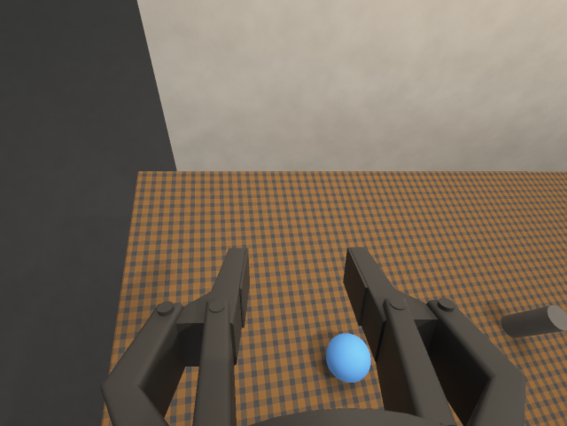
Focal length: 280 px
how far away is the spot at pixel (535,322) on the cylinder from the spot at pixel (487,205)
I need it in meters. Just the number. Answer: 0.199
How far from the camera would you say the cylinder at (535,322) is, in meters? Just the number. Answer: 0.302
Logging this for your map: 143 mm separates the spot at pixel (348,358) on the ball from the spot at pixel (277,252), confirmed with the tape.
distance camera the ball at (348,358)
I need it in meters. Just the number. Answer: 0.263
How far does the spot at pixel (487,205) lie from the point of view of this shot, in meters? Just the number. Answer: 0.463
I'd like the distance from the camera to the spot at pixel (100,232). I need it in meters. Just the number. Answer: 1.266
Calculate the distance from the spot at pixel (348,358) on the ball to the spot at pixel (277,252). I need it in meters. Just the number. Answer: 0.143
